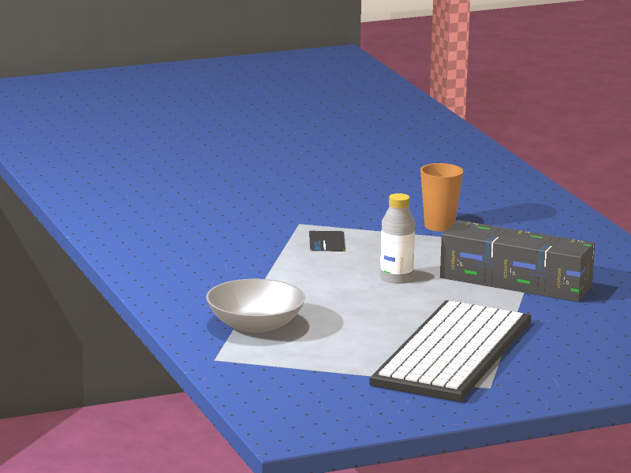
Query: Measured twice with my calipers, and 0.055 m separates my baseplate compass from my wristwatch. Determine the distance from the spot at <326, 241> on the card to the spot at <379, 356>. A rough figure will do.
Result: approx. 0.4 m
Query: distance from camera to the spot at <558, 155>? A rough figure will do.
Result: approx. 6.4 m
